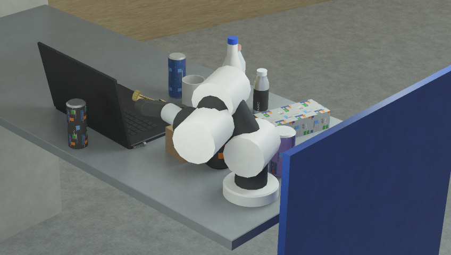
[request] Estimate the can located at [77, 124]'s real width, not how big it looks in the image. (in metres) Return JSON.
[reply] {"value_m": 0.05}
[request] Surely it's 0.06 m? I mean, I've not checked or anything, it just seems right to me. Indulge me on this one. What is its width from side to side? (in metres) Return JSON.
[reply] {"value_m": 0.05}
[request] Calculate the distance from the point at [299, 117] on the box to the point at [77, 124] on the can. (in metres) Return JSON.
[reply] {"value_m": 0.62}
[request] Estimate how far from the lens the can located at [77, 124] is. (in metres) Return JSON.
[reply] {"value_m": 2.54}
